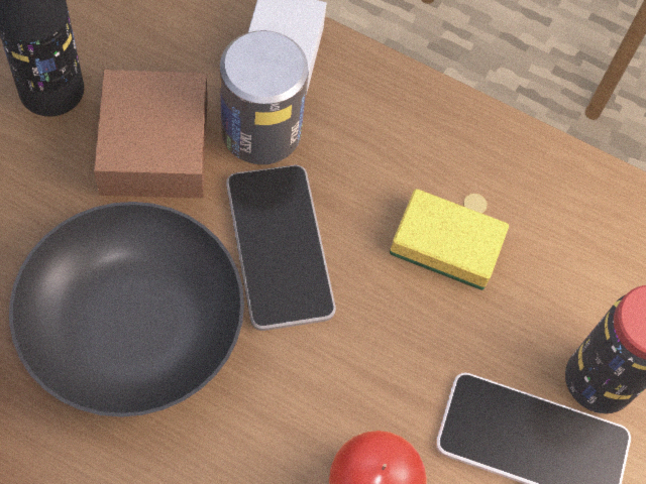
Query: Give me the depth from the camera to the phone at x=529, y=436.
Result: 0.903 m.
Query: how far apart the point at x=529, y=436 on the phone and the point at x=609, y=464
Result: 0.068 m.
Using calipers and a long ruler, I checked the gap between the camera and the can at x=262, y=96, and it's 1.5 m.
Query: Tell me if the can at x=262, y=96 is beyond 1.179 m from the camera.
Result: Yes.
